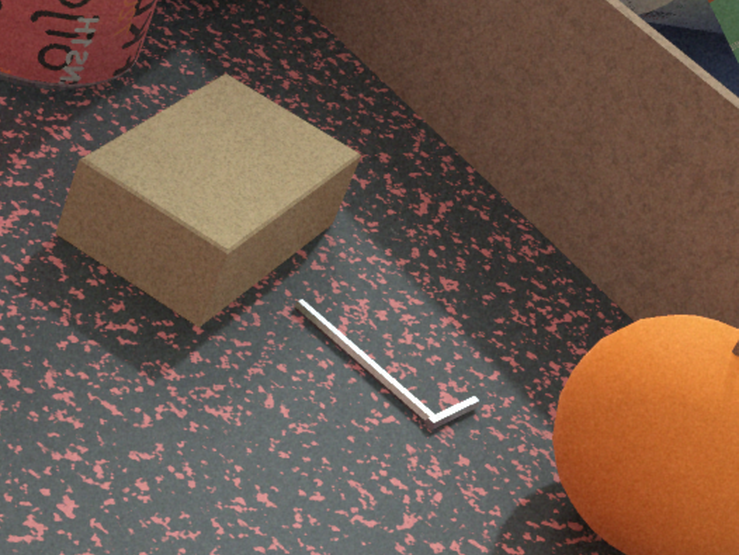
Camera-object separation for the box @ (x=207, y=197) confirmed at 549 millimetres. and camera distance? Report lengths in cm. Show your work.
Distance = 54.9 cm (your figure)
Answer: 54.9 cm
